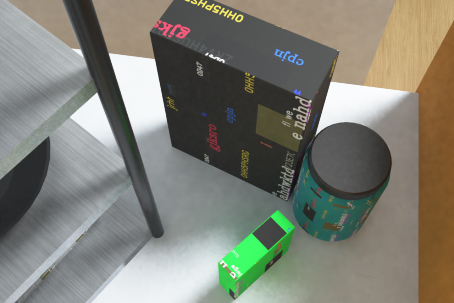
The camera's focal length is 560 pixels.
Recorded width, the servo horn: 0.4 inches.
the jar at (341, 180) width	3.2 inches.
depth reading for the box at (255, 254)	20.8 inches.
